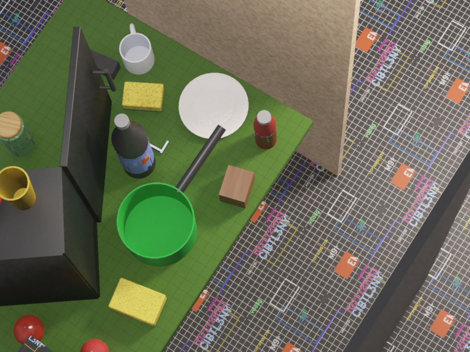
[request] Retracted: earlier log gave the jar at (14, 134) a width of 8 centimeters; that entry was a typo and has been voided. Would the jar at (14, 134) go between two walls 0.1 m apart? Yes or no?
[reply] yes
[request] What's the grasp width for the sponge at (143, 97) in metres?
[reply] 0.09 m
